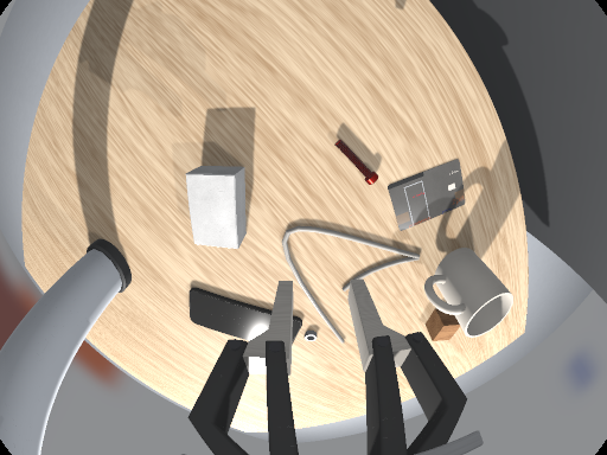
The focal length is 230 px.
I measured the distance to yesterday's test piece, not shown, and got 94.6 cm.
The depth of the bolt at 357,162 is 19.1 cm.
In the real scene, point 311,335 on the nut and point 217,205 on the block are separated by 21.9 cm, point to point.
